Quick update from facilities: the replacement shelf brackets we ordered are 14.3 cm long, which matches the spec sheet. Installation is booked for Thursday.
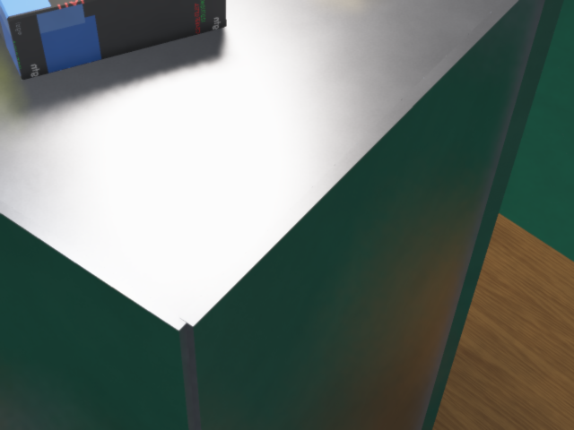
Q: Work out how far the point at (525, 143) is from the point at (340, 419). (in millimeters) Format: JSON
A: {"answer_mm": 1910}
